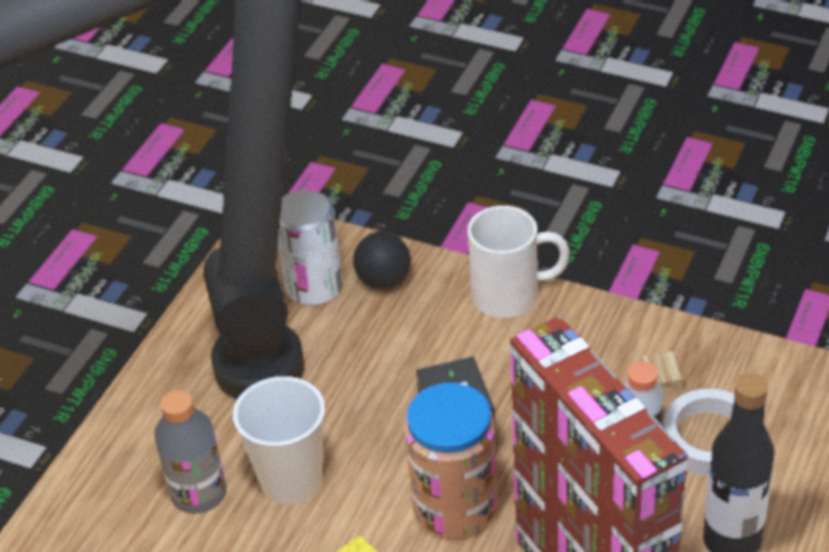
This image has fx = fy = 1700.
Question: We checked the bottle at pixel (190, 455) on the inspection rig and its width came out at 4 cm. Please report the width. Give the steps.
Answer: Physical size ~ 4.0 cm, as given
So the width is 4.0 cm.
